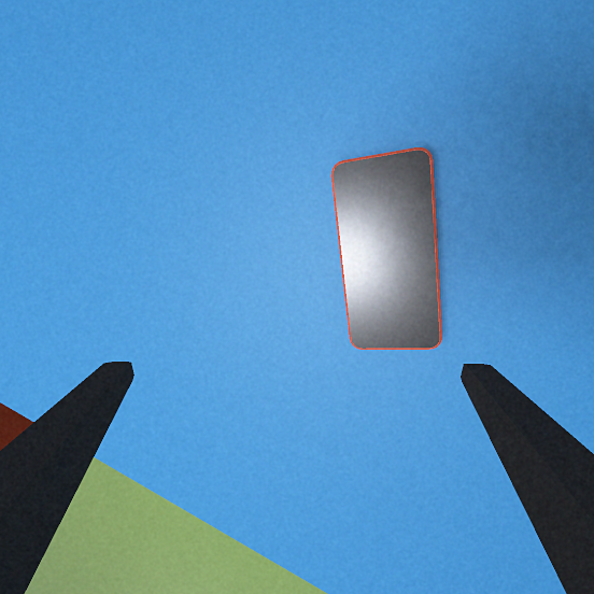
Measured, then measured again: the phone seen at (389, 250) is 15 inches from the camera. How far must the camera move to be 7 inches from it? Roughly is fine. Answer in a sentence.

That comes to 8 inches.

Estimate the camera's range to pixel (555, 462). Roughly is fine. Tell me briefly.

4 inches from the camera.

